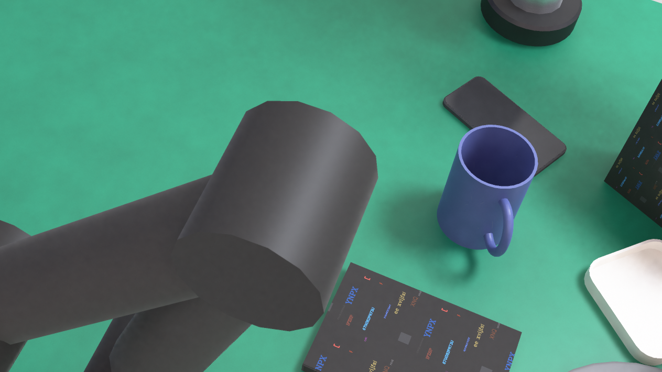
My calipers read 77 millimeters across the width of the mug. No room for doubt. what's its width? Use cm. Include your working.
True size ~ 7.7 cm (as stated)
No estimate is needed, so the answer is 7.7 cm.
